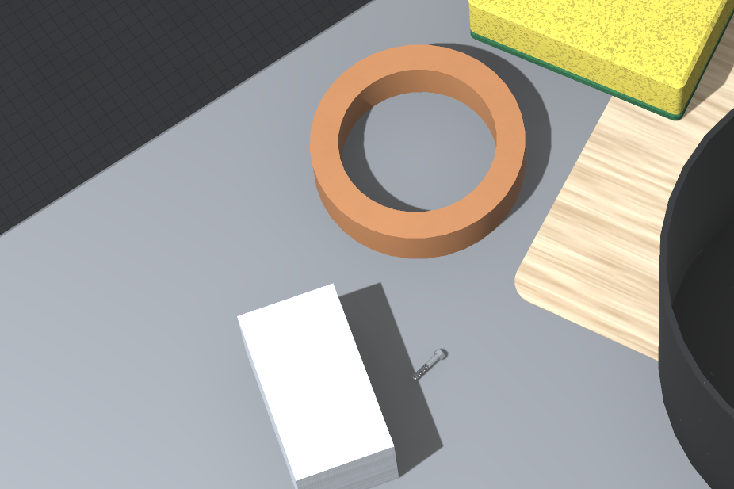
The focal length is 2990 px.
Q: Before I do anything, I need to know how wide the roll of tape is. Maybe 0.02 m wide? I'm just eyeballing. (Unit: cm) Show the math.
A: Depth ≈ 142.6 cm
Endpoints: (310, 151), (525, 151)
Span in pixels = 525 - 310 = 215 px
Actual span = depth * span in pixels / focal length = 142.6 * 215 / 2990 = 10.3 cm
